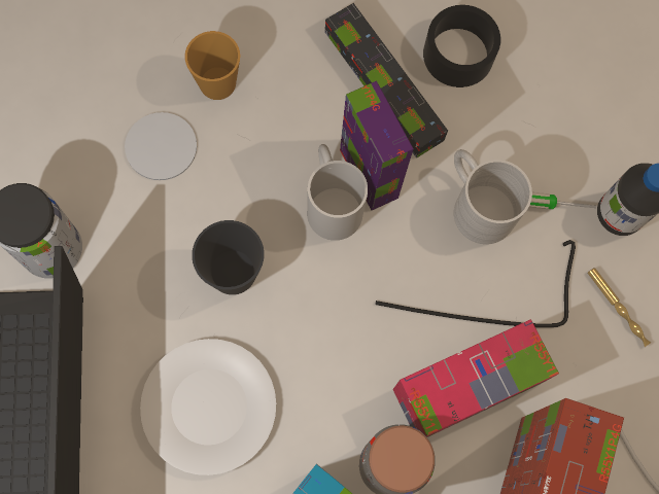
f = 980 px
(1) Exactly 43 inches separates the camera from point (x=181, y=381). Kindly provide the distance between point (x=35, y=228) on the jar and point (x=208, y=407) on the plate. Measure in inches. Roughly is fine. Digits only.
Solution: 11
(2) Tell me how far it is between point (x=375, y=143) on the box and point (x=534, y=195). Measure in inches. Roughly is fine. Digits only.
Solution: 10
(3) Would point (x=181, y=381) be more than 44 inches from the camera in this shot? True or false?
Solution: false
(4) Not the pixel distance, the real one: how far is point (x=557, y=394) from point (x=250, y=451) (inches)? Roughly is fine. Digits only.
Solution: 14
